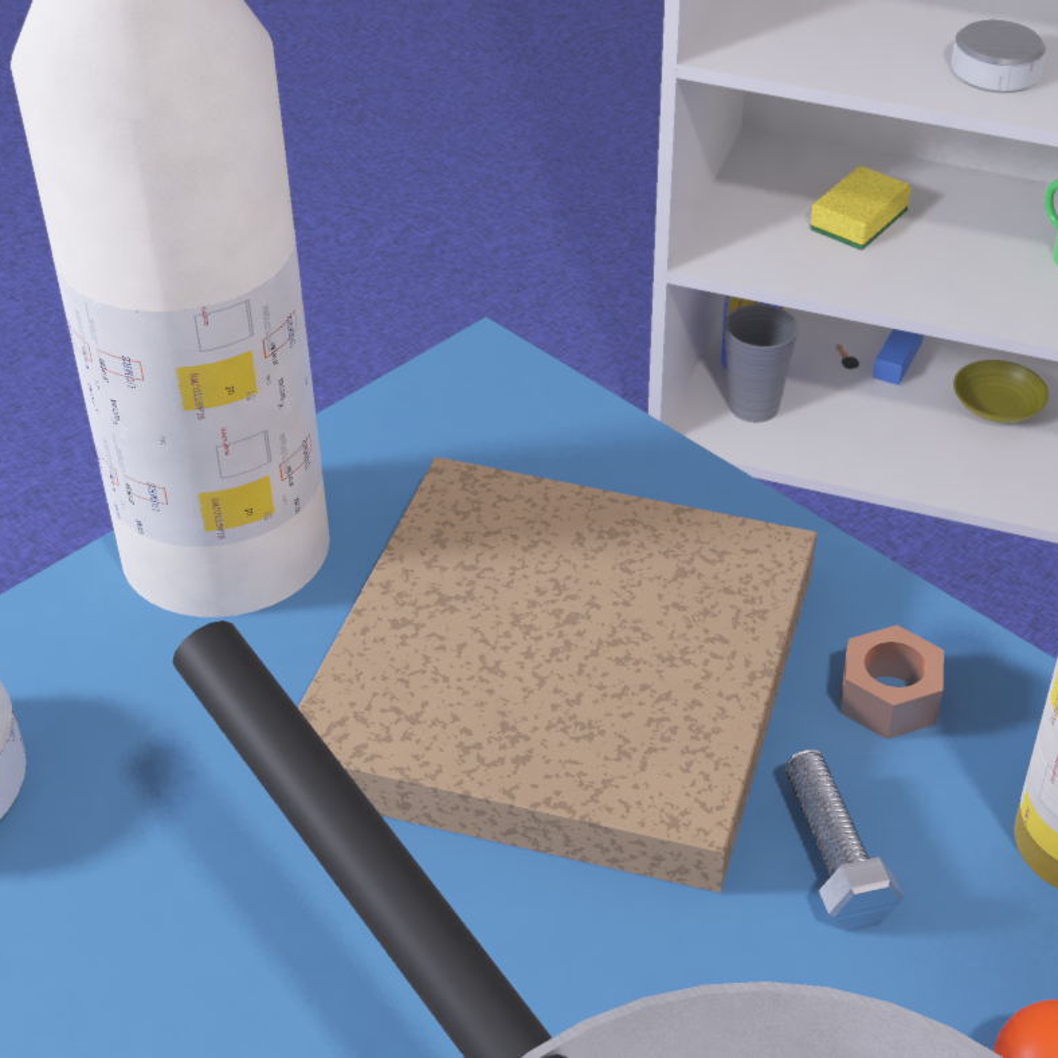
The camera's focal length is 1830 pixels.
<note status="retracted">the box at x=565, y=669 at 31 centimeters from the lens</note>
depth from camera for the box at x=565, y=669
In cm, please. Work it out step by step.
True size: about 17.3 cm
Opposite edges: (348, 616), (771, 713)
Apparent size = sqrt((771 - 348)^2 + (713 - 616)^2) = 434 px
Distance from the camera = focal length * true size / apparent size = 1830 * 17.3 / 434 = 72.9 cm
